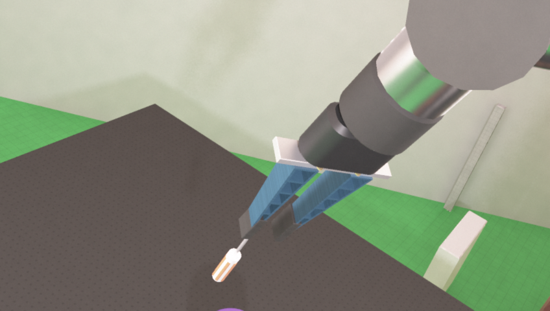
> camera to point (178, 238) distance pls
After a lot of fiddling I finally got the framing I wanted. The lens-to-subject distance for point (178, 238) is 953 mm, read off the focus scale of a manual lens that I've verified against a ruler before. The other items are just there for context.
953 mm
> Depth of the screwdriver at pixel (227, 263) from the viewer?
526 mm
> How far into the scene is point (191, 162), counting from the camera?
1122 mm
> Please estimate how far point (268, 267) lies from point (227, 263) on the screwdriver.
432 mm
